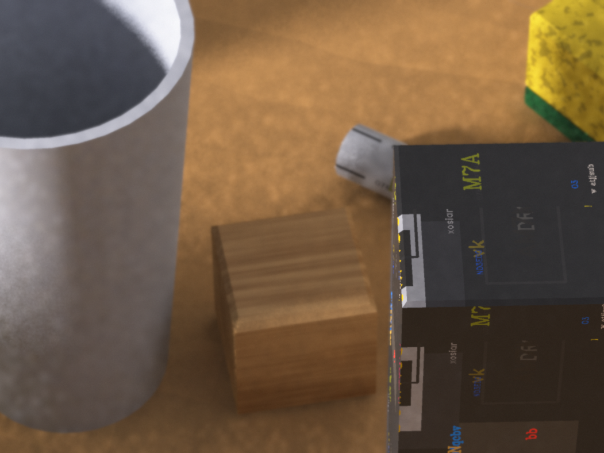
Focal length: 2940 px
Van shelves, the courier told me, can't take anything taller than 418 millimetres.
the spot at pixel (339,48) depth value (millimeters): 785
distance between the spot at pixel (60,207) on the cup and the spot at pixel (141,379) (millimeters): 80
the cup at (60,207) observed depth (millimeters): 628
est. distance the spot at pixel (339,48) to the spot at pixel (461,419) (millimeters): 282
